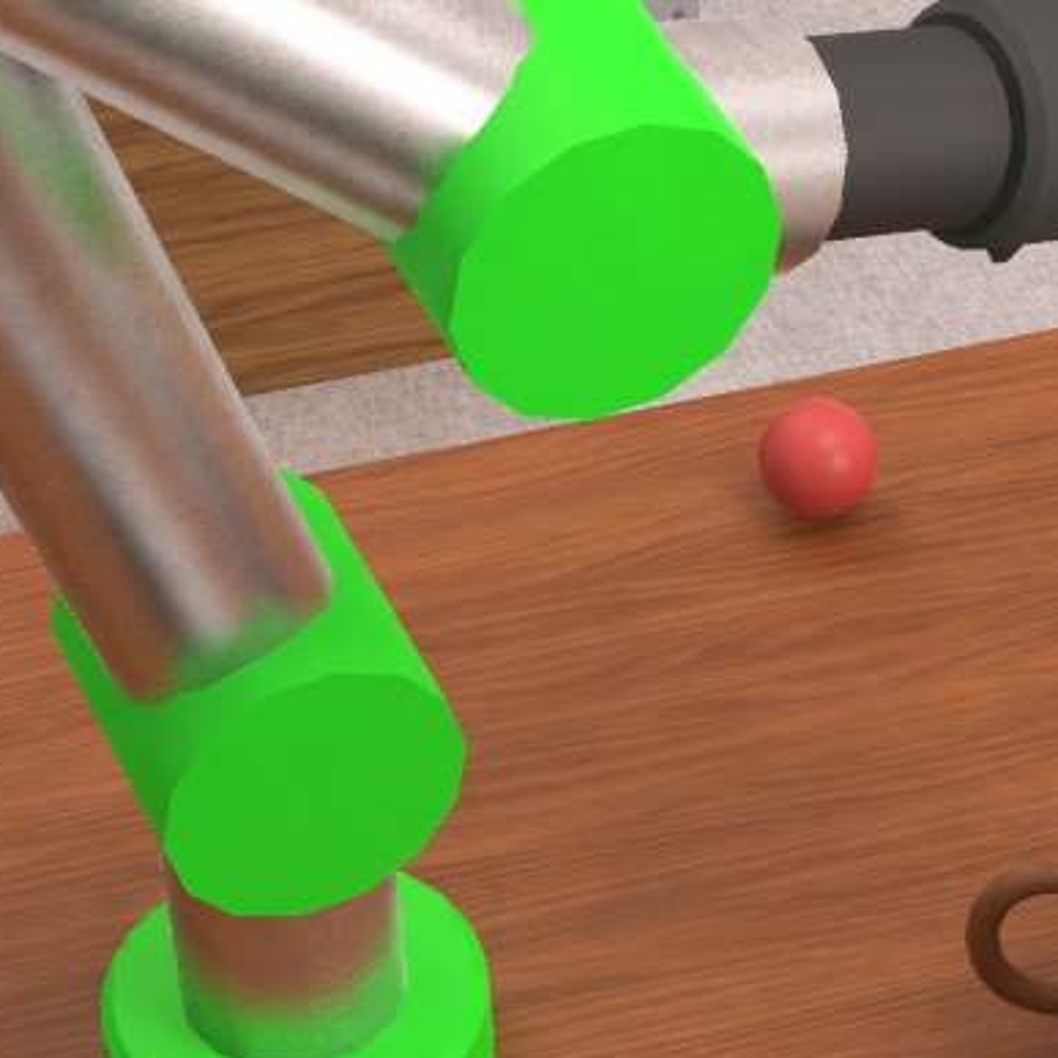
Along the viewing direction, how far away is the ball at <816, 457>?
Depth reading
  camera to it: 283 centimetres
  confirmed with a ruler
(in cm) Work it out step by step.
Depth ≈ 283.0 cm, as given
Answer: 283.0 cm
